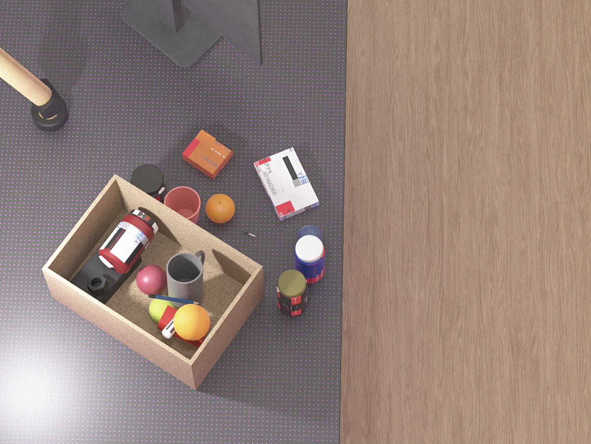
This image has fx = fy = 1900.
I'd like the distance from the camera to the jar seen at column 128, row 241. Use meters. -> 4.04 m
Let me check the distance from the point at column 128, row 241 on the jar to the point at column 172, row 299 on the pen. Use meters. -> 0.17 m
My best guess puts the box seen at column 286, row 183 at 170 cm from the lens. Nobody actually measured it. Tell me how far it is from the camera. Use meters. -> 4.2 m
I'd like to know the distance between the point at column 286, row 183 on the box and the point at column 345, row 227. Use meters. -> 0.74 m
